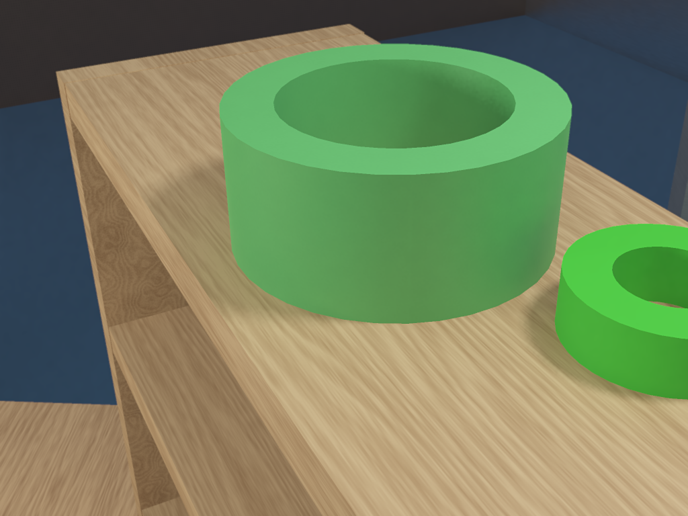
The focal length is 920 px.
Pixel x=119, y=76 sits 45 cm from the camera.
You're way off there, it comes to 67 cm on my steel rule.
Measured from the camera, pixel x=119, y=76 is 67 cm away.
